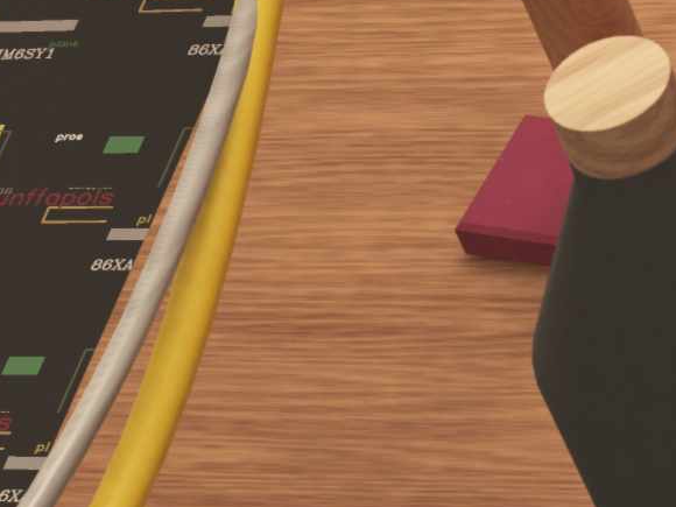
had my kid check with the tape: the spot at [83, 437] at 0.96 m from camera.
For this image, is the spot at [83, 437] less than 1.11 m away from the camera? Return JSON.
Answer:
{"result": true}
